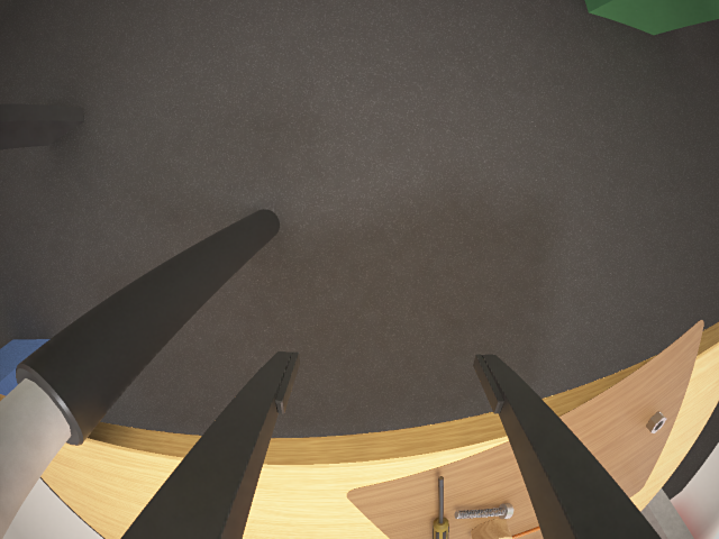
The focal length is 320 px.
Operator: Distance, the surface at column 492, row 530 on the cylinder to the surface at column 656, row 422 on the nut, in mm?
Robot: ~186 millimetres
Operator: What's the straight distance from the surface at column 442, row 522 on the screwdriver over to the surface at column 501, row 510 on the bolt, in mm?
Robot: ~55 millimetres
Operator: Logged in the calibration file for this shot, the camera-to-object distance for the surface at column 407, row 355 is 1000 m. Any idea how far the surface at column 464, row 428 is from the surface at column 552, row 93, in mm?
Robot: ~991 millimetres
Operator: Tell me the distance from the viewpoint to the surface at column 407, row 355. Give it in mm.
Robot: 1000 m can't be right. It looks like about 1020 millimetres.
